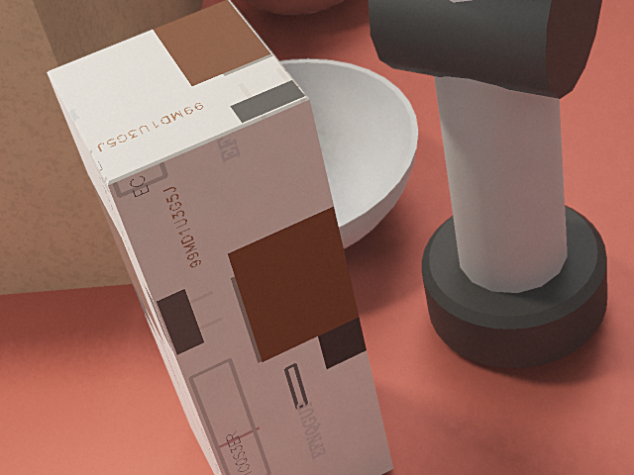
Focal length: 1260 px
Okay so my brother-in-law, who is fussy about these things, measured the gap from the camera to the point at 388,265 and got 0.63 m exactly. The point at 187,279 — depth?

0.425 m

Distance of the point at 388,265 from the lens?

0.63 m

